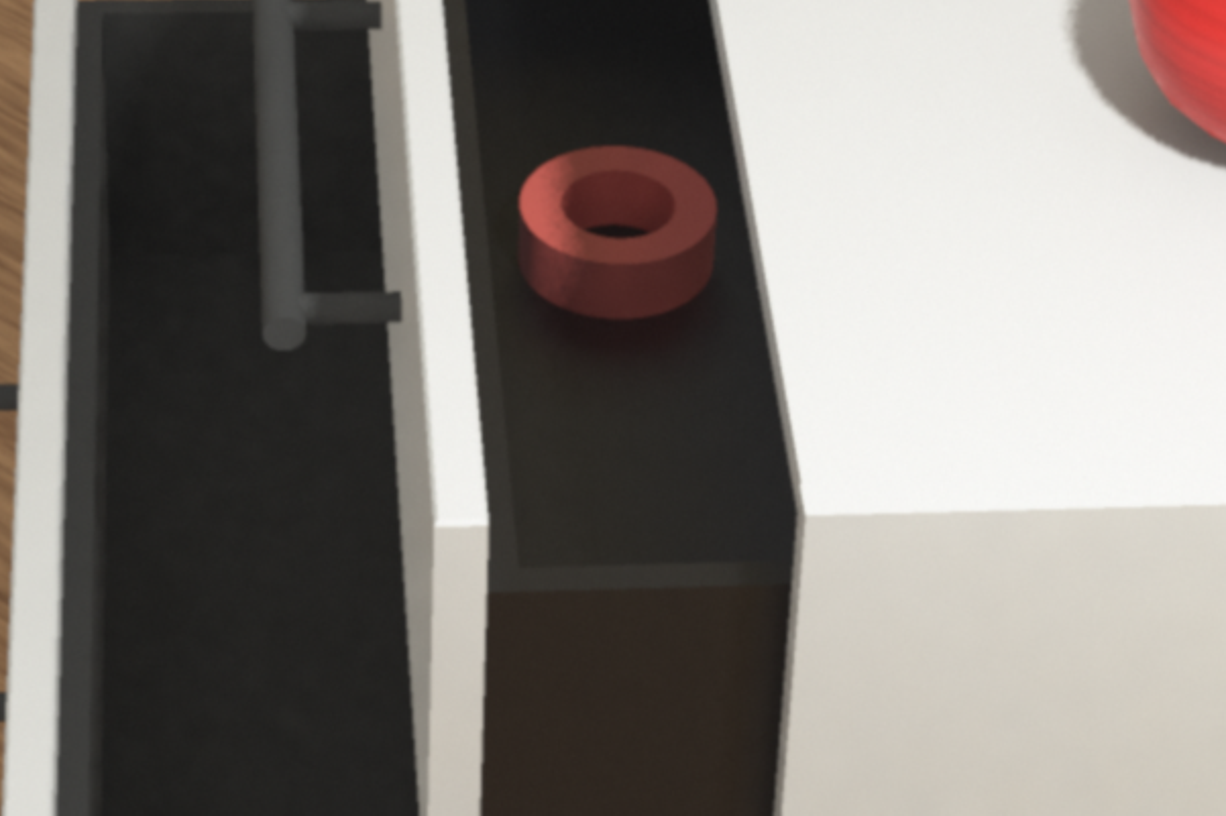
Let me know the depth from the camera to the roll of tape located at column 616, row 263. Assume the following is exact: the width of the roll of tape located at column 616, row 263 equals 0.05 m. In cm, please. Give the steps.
Actual span ≈ 5.0 cm (as stated)
Edge pixels: (520, 232), (713, 232)
Span in the image = 713 - 520 = 193 px
Focal length ≈ 4660 px
Depth = focal length × actual span / span in the image = 4660 × 5.0 / 193 = 120.7 cm
